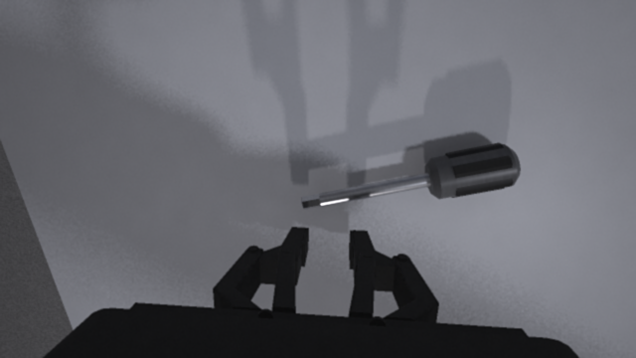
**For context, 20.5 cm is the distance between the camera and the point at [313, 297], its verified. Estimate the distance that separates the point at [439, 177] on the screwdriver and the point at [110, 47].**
19.3 cm.

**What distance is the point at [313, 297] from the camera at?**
20.5 cm.

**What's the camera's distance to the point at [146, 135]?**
19 cm.

